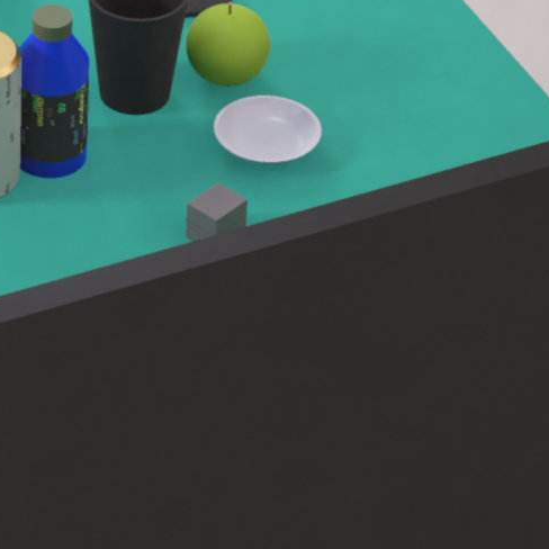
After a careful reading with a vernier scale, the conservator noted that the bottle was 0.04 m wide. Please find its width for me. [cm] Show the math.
Physical span ~ 4.0 cm (from the question)
No estimate is needed, so the answer is 4.0 cm.
